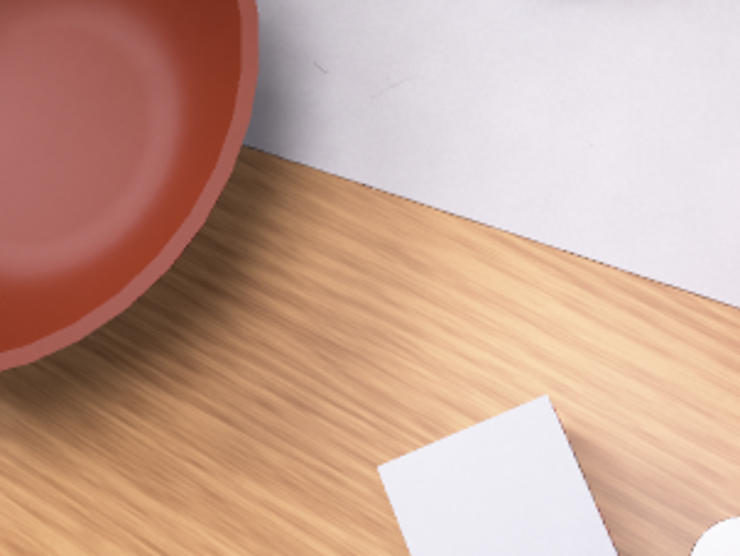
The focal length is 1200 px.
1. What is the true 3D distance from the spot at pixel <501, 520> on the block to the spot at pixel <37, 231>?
0.108 metres
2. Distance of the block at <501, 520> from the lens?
0.173 metres
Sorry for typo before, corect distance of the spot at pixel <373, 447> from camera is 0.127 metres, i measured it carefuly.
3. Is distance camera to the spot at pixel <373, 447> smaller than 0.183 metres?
yep
